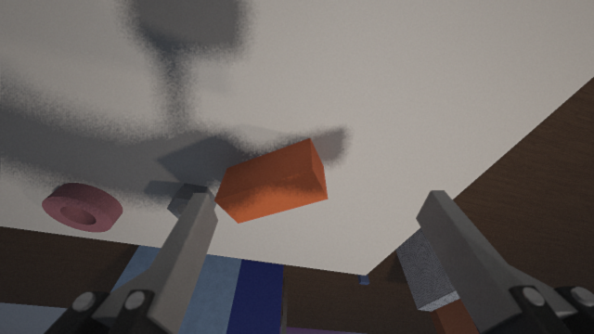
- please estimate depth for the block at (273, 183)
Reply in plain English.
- The block at (273, 183) has a depth from the camera of 15.8 centimetres.
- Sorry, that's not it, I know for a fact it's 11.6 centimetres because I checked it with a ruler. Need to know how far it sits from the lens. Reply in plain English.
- The depth of the block at (273, 183) is 11.6 centimetres.
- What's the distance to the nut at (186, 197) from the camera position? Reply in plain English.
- The z-distance from the camera to the nut at (186, 197) is 15 centimetres.
